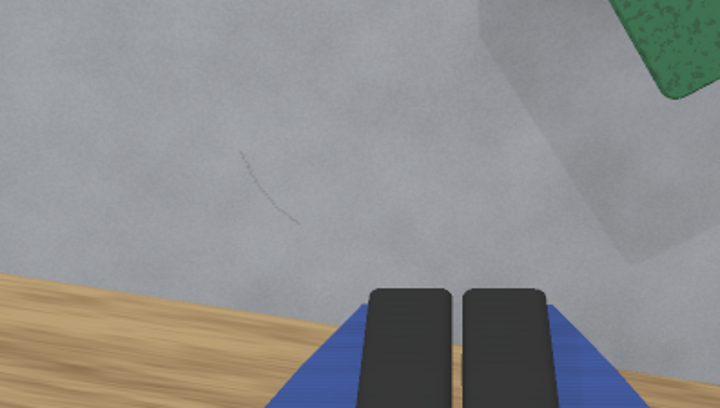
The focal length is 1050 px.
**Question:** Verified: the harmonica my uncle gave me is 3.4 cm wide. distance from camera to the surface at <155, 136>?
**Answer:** 25.4 cm

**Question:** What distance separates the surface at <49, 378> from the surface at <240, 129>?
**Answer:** 9.6 cm

